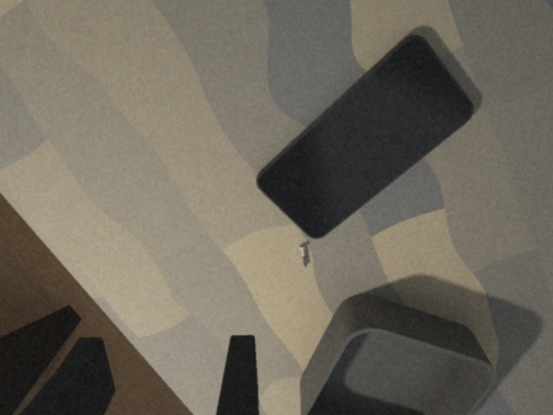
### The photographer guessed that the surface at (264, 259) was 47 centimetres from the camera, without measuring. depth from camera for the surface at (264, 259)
35.3 centimetres.

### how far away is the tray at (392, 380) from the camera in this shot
40.2 centimetres.

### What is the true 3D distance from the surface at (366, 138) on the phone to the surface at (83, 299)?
147.6 centimetres.

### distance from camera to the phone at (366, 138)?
29.8 centimetres.

